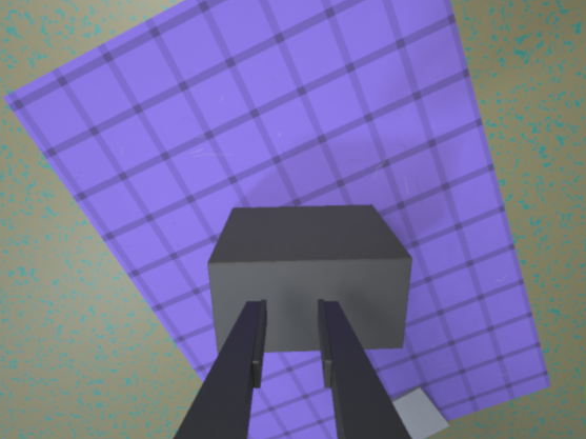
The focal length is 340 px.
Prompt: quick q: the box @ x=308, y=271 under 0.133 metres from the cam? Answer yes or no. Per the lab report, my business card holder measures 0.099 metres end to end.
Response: no

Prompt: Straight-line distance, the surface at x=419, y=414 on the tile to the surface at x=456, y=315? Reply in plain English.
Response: 0.109 metres

